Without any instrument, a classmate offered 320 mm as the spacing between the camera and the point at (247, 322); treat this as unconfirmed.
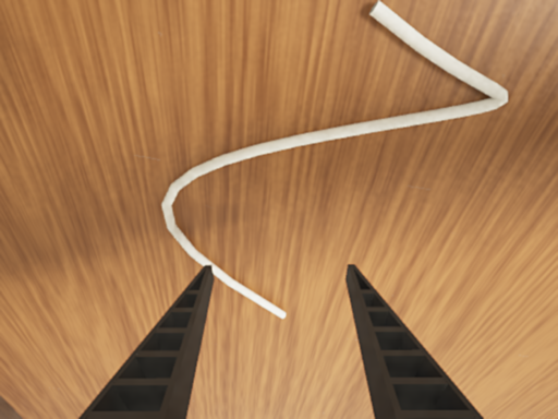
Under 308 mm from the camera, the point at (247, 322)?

Yes.

